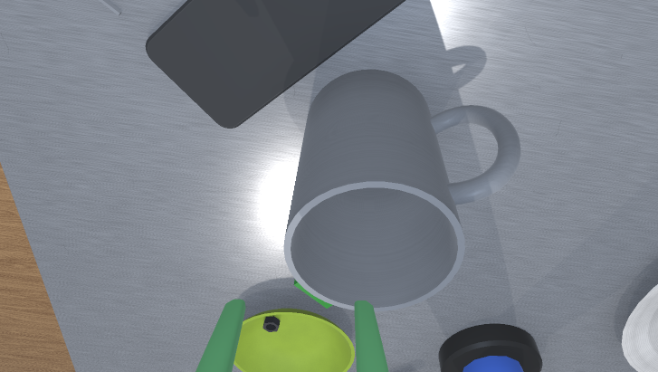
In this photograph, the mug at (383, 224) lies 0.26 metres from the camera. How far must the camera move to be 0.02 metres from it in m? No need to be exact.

0.24 metres

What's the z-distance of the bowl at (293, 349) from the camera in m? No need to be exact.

0.42 metres

